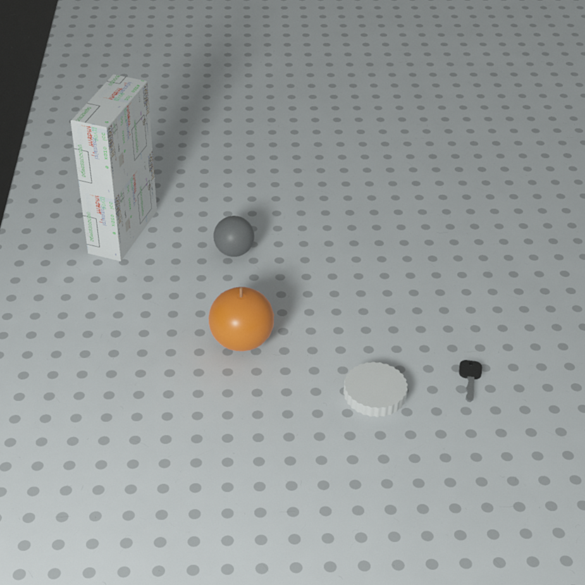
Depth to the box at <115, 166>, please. 1066 mm.
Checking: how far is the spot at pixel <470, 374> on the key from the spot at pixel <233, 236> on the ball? I get 281 mm.
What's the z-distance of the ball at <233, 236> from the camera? Roughly 1116 mm.
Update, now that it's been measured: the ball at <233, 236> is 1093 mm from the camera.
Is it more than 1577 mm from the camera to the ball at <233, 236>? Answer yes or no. No
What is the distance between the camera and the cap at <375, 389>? The camera is 971 mm from the cap at <375, 389>.
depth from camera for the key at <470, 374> The depth is 998 mm.
